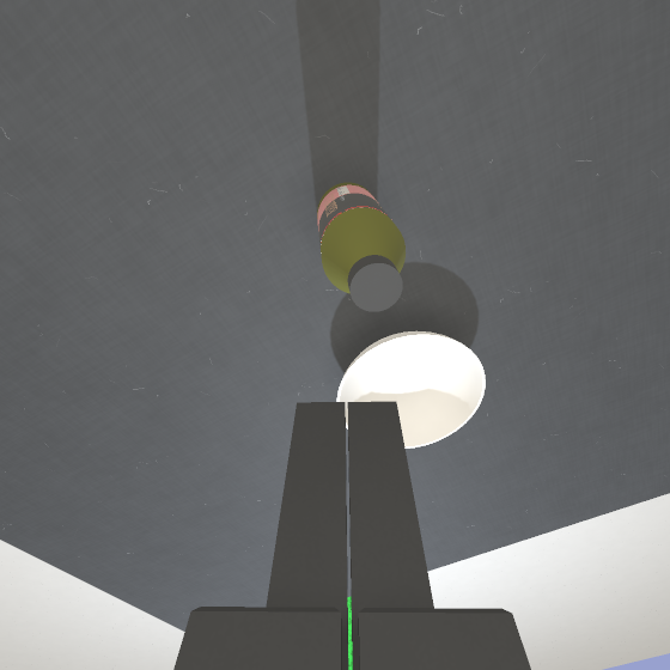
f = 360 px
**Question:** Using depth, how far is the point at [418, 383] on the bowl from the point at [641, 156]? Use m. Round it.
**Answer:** 0.32m

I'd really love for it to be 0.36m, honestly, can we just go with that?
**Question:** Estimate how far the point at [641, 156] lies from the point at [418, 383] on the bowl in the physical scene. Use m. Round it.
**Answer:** 0.32m

